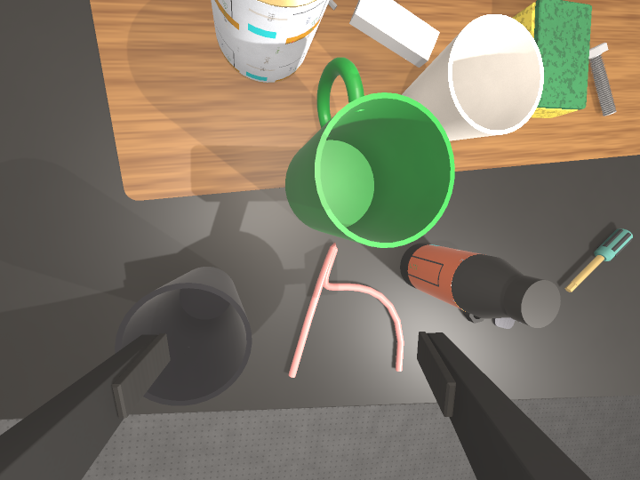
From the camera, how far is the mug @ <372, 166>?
Approx. 286 millimeters
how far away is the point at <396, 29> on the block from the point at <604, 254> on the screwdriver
Approx. 339 millimeters
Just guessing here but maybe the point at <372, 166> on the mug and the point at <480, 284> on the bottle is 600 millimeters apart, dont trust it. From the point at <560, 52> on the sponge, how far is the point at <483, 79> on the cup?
Approx. 103 millimeters
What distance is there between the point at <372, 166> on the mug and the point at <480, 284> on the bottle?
Approx. 136 millimeters
